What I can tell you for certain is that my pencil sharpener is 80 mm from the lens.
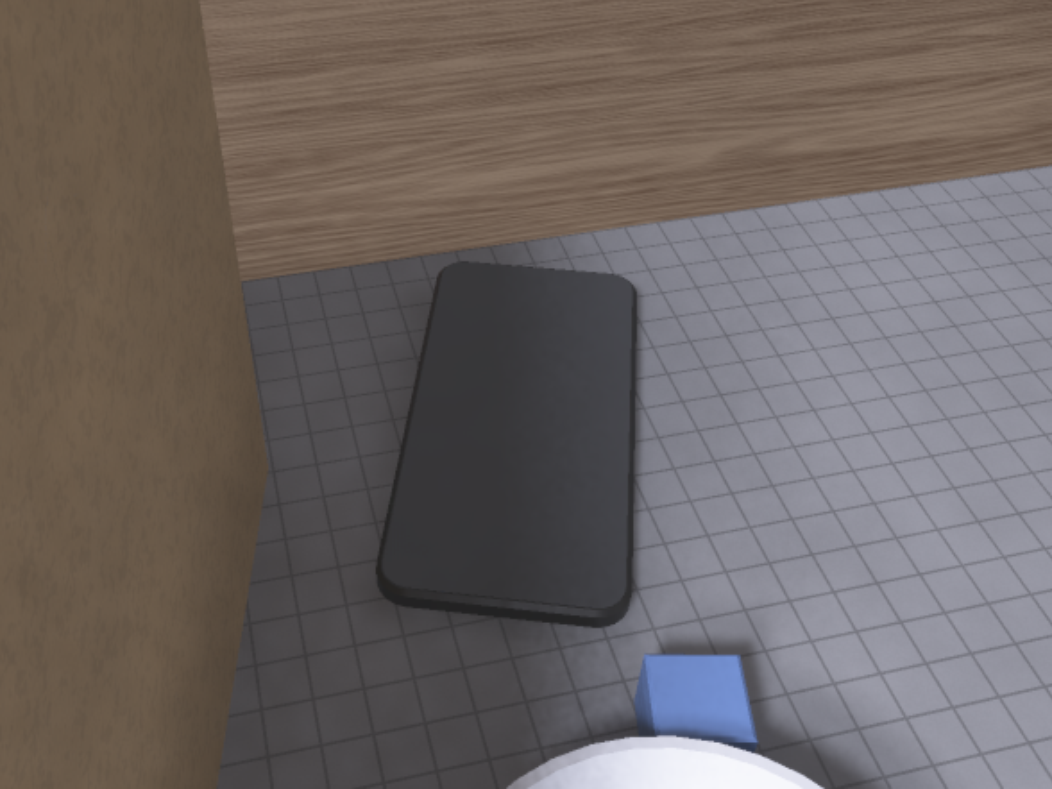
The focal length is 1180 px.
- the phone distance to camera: 378 mm
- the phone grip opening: 74 mm
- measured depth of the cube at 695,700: 295 mm
